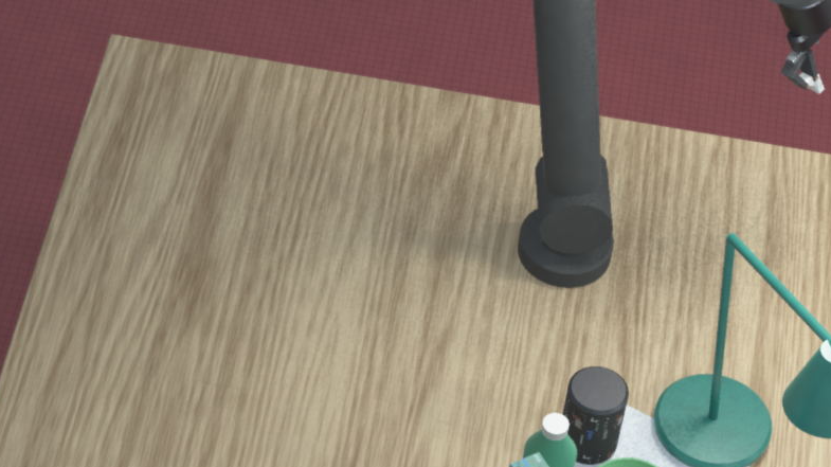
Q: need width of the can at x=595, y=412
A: ~0.07 meters.
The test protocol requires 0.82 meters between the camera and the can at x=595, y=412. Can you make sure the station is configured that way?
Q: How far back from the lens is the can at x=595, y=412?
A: ~2.9 meters.
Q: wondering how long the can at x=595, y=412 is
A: ~0.12 meters.
